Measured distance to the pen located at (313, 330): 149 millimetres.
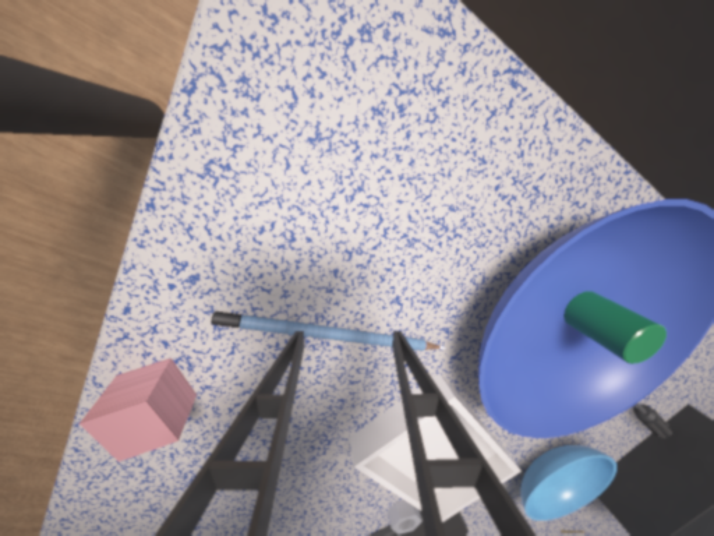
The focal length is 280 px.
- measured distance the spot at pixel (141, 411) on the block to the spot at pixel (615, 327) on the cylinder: 239 millimetres
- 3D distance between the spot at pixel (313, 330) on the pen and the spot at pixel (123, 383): 93 millimetres
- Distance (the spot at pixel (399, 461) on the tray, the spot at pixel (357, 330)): 127 millimetres
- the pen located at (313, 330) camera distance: 149 millimetres
